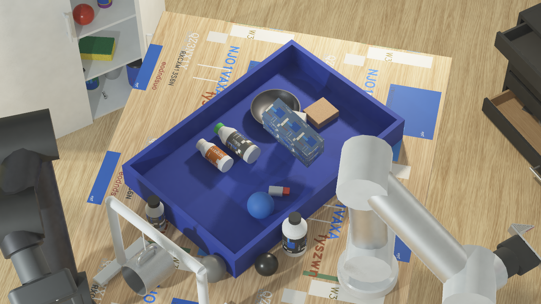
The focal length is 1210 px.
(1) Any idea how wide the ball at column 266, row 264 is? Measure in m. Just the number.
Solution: 0.06
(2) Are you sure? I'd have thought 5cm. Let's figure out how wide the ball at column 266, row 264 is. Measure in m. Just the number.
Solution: 0.06
